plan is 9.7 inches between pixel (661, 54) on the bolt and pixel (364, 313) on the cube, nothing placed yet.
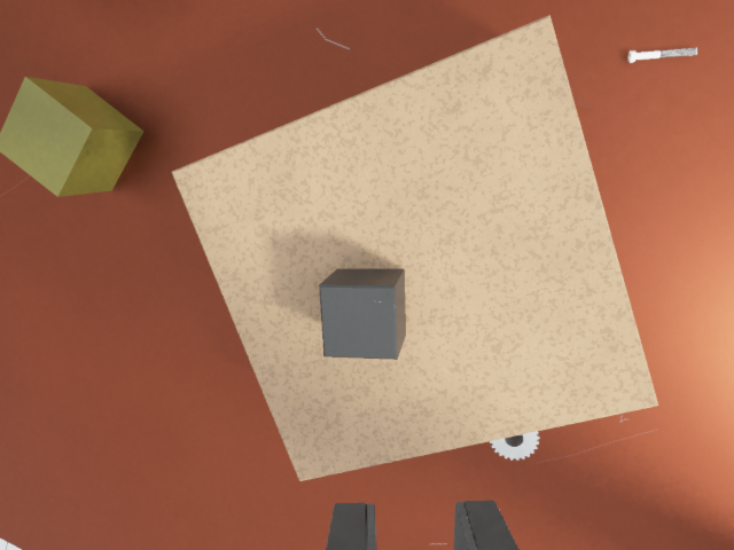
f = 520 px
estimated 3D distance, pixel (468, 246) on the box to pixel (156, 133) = 7.5 inches.
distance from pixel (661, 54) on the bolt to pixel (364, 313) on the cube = 6.9 inches.
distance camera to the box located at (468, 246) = 7.8 inches.
